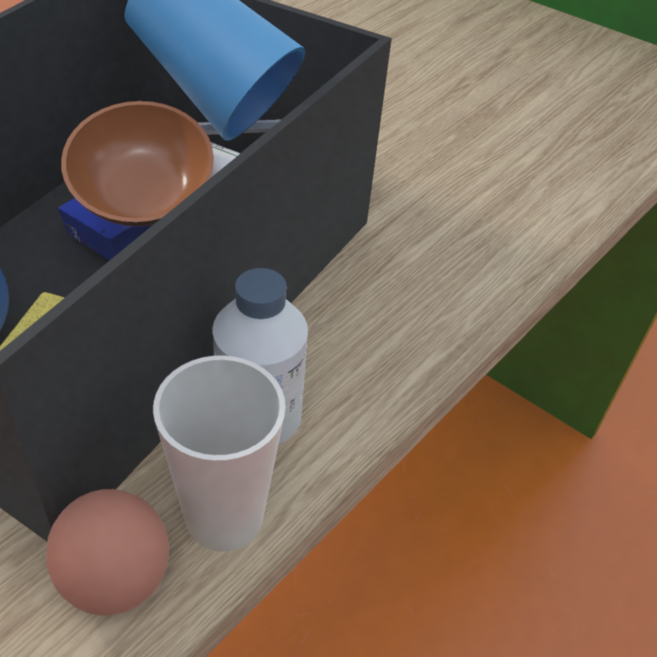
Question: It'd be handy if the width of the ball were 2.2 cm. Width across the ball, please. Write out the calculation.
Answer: Distance ≈ 44.4 cm
Edge pixels: (46, 552), (168, 552)
Size in the image = 168 − 46 = 122 px
Focal length ≈ 820 px
True size = distance × size in the image / focal length = 44.4 × 122 / 820 = 6.6 cm
